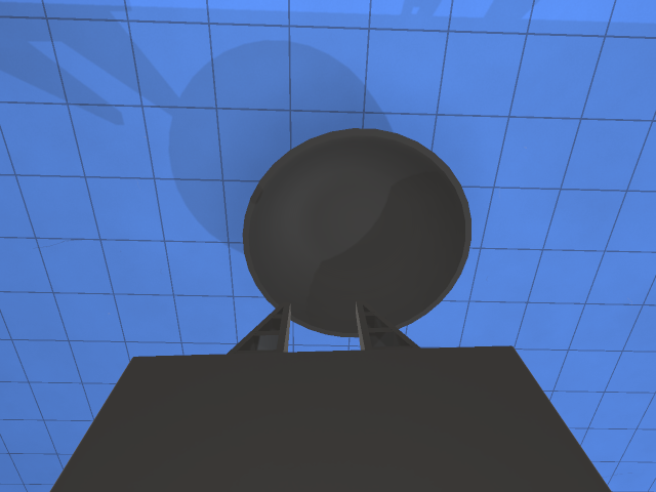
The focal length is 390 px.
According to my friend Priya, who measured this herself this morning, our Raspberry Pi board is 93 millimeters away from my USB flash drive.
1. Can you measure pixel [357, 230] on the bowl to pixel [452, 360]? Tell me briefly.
approx 126 millimeters
